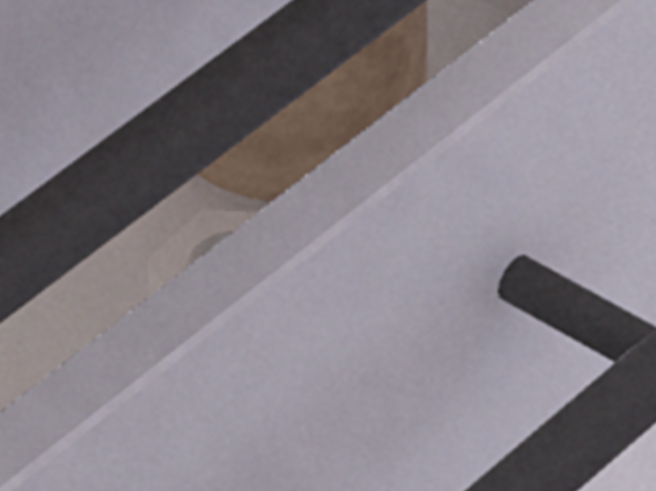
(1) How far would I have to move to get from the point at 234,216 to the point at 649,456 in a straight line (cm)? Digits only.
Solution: 16.7
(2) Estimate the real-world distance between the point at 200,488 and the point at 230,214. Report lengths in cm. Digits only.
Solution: 10.1
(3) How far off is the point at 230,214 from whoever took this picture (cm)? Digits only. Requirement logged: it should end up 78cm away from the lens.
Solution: 75.1
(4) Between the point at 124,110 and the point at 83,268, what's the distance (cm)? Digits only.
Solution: 13.9
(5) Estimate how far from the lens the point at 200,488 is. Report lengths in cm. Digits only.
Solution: 65.8
